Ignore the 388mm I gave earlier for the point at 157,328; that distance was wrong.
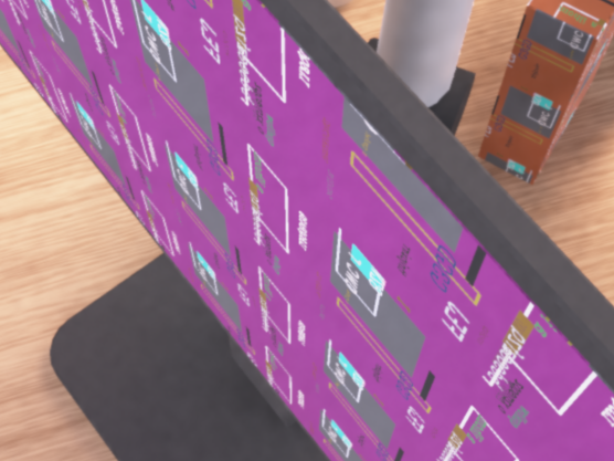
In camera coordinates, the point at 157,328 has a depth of 689mm.
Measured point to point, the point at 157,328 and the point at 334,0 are 264mm apart.
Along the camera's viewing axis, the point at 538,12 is 587mm out.
